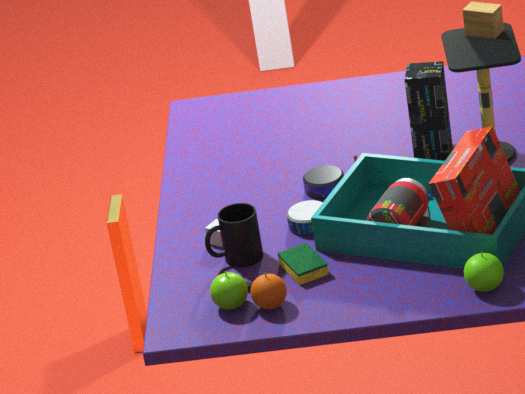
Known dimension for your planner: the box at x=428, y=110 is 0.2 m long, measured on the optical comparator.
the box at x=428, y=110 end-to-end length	0.2 m
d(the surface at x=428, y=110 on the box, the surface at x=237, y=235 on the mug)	0.5 m
